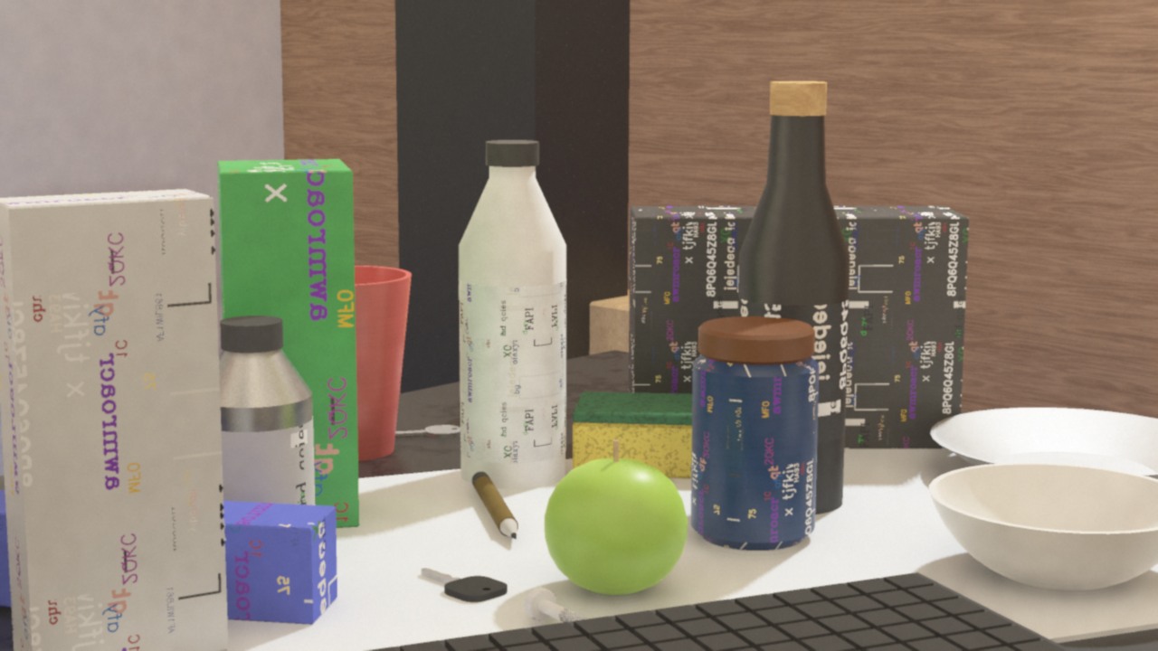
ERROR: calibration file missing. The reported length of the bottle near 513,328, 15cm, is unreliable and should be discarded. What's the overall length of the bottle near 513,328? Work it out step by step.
Depth: about 100.5 cm
Edge pixels: (512, 140), (512, 488)
Apparent span = 488 - 140 = 348 px
Focal length: about 1780 px
Actual span = depth * apparent span / focal length = 100.5 * 348 / 1780 = 19.6 cm
